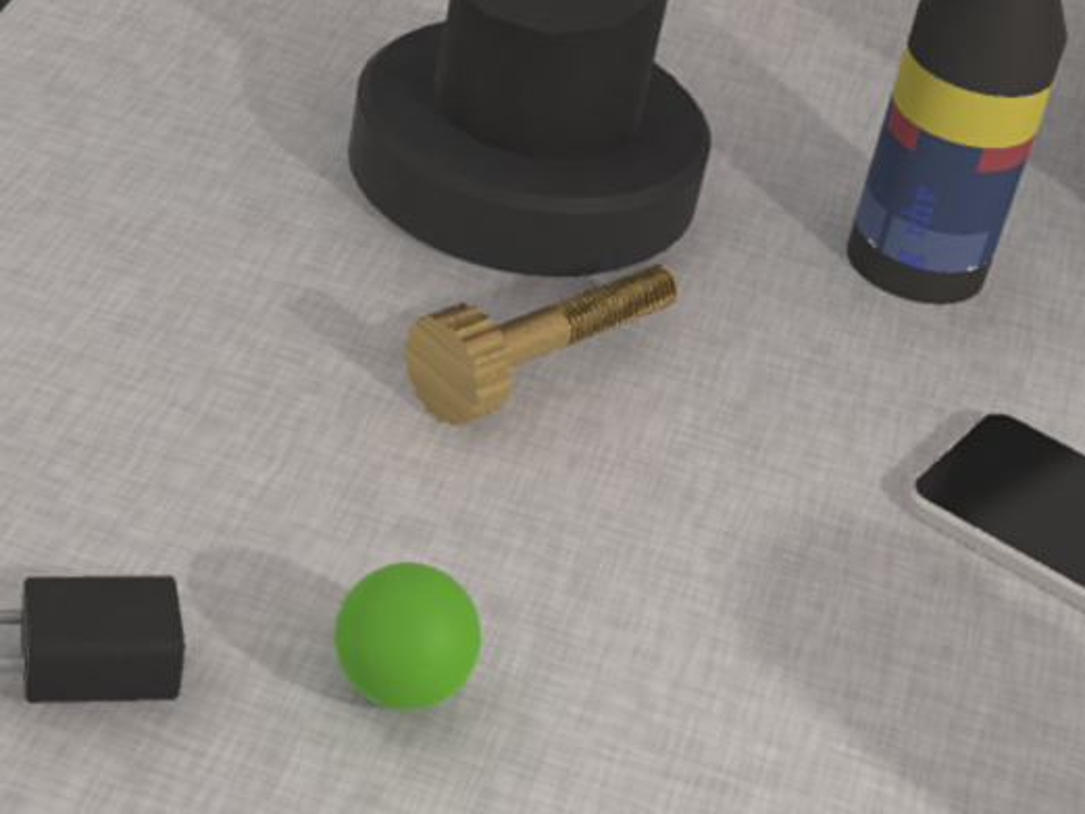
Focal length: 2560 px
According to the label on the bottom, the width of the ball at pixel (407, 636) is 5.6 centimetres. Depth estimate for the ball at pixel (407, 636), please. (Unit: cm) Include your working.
Real size: about 5.6 cm (your figure)
Endpoints: (334, 636), (480, 636)
Size in the image = 480 - 334 = 146 px
Depth = focal length * real size / size in the image = 2560 * 5.6 / 146 = 98.2 cm
